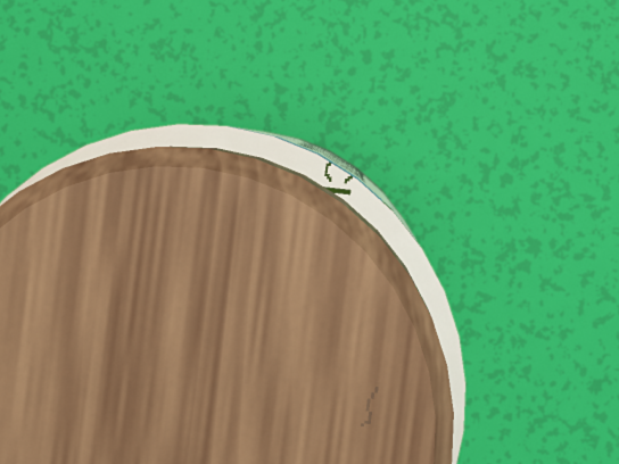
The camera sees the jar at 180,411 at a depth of 14.9 cm.
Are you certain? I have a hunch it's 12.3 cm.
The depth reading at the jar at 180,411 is 14.9 cm.
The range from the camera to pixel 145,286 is 14.8 cm.
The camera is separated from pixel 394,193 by 26 cm.
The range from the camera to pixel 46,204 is 14.8 cm.
